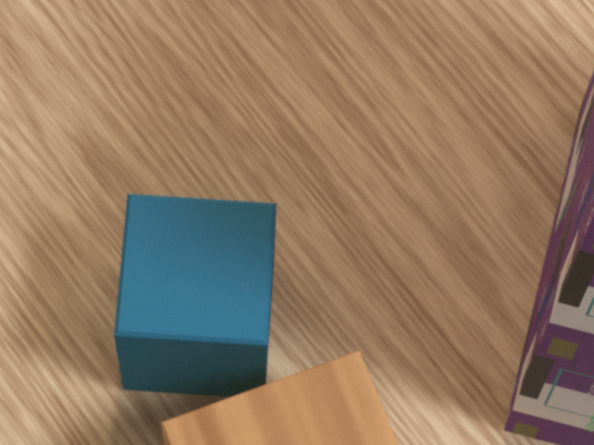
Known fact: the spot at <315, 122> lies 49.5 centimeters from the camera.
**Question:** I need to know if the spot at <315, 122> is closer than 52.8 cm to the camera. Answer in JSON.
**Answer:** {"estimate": true}

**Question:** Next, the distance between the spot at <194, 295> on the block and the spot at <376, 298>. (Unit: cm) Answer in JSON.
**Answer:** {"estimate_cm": 5.7}

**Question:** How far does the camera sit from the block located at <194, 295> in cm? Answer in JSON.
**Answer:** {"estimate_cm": 43.7}

